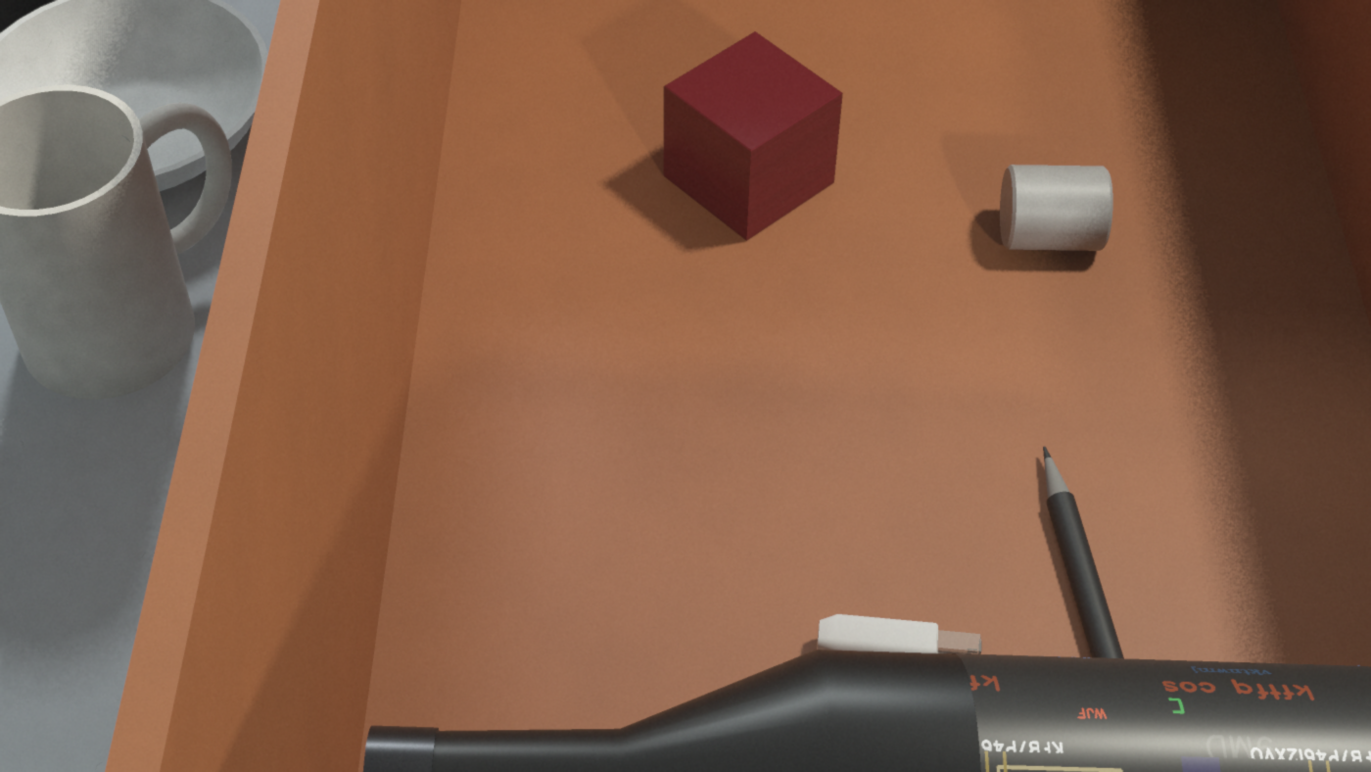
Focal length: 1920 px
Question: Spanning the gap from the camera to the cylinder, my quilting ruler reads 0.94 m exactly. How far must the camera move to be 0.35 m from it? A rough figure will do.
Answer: 0.59 m

